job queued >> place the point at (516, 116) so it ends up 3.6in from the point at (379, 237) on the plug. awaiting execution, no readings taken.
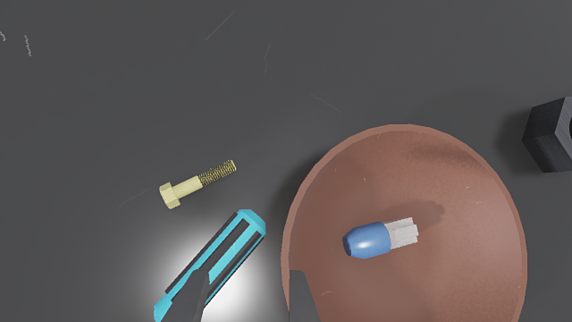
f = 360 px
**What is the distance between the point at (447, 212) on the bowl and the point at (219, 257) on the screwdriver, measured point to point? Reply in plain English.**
The segment joining the point at (447, 212) on the bowl and the point at (219, 257) on the screwdriver has a length of 4.5in.

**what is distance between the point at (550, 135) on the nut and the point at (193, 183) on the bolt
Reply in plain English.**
A straight line from the point at (550, 135) on the nut to the point at (193, 183) on the bolt would be 7.2in long.

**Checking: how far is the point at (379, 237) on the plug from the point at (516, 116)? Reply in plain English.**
Going straight from the point at (379, 237) on the plug to the point at (516, 116) covers 4.6in.

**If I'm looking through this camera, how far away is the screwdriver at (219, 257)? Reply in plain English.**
The screwdriver at (219, 257) is at a depth of 5.7in.

